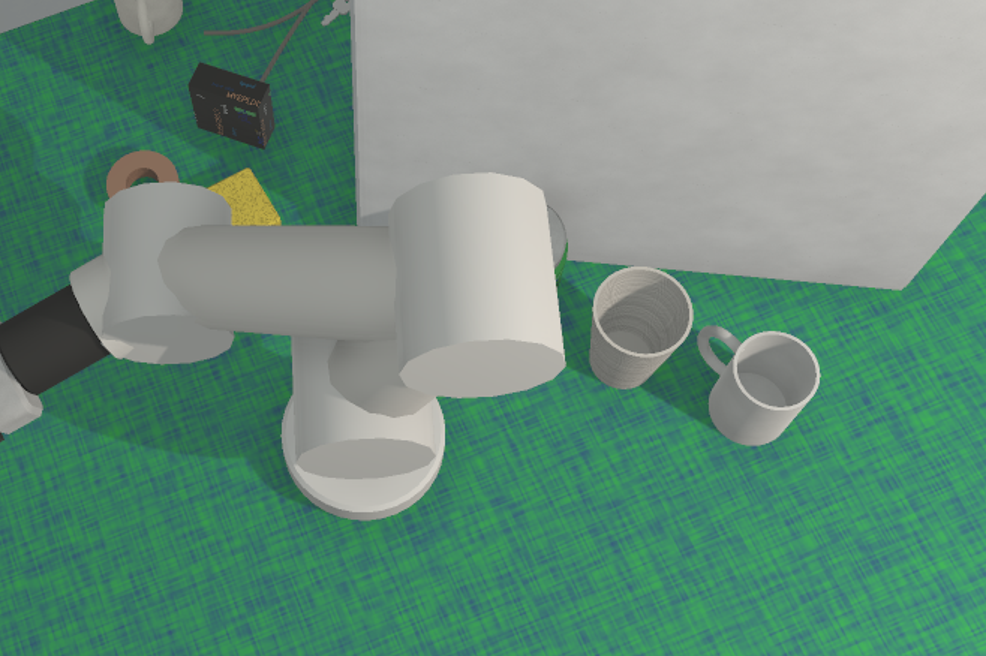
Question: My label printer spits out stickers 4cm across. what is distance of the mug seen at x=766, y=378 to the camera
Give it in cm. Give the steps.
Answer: Actual size ≈ 8.3 cm
Endpoints: (715, 385), (817, 385)
Size in the image = 817 − 715 = 102 px
Focal length ≈ 1410 px
Distance from the camera = focal length × actual size ÷ size in the image = 1410 × 8.3 ÷ 102 = 114.7 cm
